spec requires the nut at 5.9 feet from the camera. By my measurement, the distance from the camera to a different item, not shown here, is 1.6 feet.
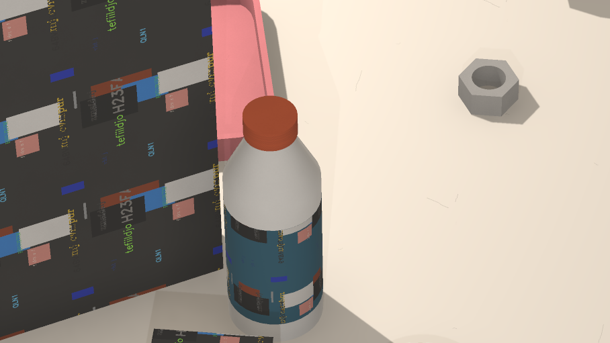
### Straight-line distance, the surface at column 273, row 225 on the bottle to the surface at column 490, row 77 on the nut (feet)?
~0.9 feet

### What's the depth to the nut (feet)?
~6.7 feet

